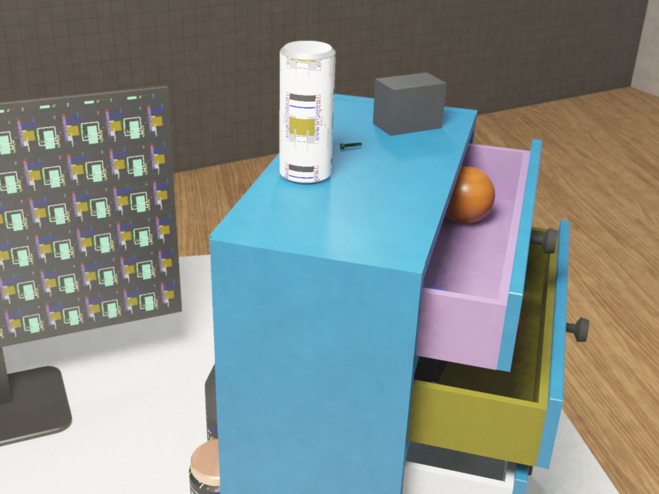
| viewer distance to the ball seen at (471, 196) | 96.5 centimeters |
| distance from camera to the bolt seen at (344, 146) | 93.6 centimeters |
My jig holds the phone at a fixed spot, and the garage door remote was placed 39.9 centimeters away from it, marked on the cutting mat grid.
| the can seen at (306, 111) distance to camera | 81.1 centimeters |
